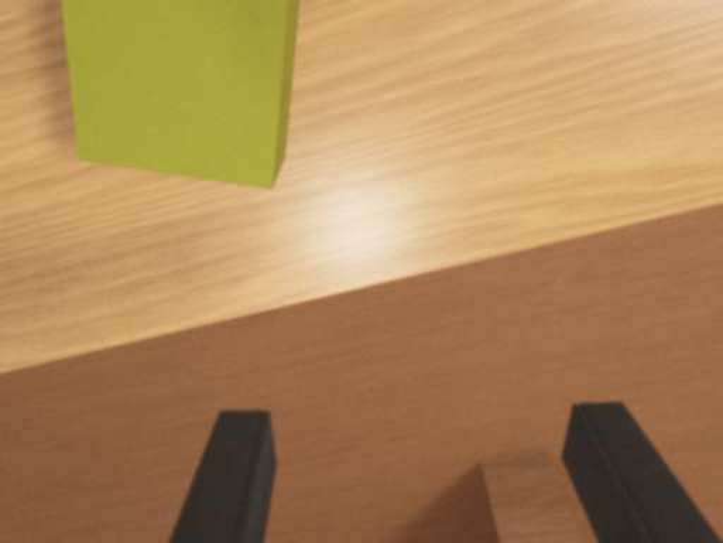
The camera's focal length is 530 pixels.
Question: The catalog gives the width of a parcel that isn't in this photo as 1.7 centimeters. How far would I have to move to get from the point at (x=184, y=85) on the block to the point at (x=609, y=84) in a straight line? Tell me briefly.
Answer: Just about 15.6 centimeters.

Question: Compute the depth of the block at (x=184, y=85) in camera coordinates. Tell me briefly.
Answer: Depth: 16.9 centimeters.

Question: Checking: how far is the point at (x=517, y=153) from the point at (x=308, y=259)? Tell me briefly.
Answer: 10.1 centimeters

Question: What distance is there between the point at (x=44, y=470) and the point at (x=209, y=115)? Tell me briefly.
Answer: Around 156.7 centimeters.

